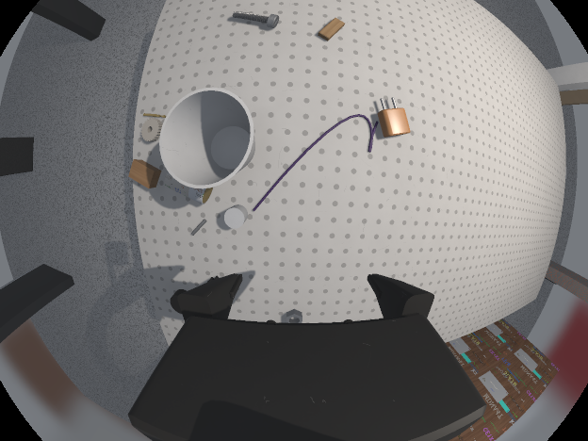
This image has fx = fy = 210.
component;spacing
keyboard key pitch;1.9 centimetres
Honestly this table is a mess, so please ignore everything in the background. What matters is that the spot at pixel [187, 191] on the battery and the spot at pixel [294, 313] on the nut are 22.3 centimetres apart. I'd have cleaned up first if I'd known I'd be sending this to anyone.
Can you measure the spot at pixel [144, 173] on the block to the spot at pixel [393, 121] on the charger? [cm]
The spot at pixel [144, 173] on the block and the spot at pixel [393, 121] on the charger are 33 centimetres apart.

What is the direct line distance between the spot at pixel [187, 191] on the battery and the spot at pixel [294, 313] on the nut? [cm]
In the real scene, the spot at pixel [187, 191] on the battery and the spot at pixel [294, 313] on the nut are separated by 22.3 centimetres, point to point.

